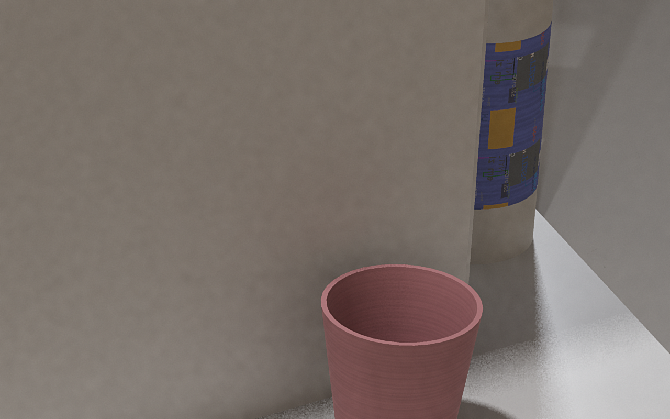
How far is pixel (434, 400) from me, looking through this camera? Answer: 134cm
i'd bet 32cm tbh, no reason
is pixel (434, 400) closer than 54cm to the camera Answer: nope
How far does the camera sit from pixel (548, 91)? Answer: 403cm
